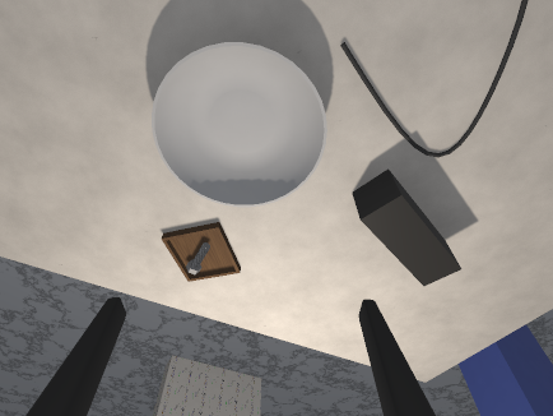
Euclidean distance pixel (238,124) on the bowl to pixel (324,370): 2559mm
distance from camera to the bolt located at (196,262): 479mm
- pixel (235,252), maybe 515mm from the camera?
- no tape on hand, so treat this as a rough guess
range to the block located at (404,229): 393mm
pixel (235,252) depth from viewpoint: 491mm
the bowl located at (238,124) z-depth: 368mm
